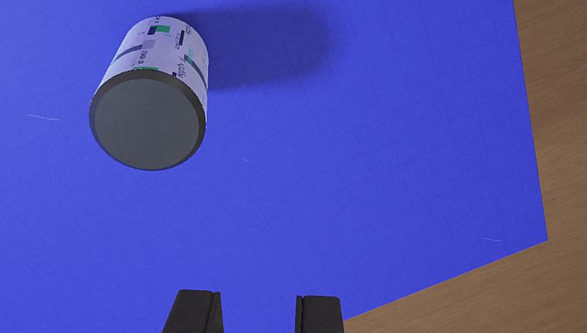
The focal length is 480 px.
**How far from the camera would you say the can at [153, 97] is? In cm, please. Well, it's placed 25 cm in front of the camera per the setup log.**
25

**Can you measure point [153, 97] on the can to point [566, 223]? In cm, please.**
137.3

